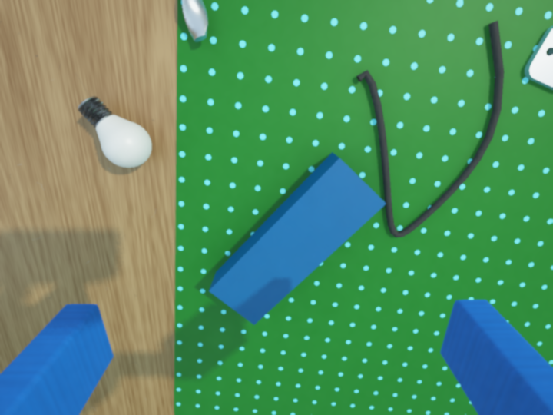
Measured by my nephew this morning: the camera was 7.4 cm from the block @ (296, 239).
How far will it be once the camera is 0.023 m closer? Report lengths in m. 0.051
